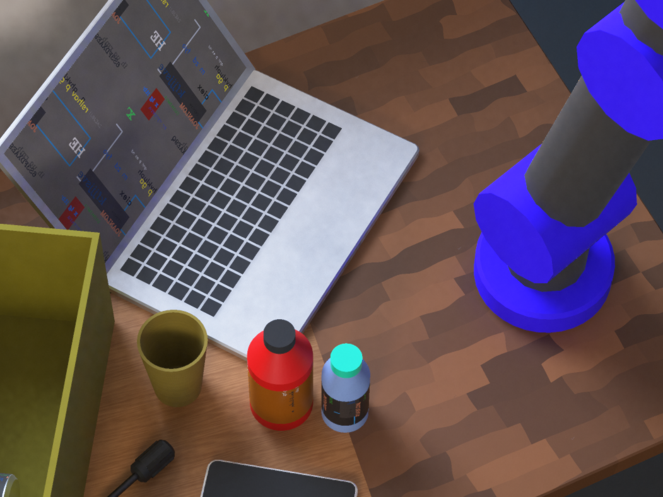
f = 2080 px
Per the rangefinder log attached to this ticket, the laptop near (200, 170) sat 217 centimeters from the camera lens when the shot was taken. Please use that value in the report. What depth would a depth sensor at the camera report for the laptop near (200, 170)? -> 217 centimeters
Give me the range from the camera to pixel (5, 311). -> Approx. 208 centimeters
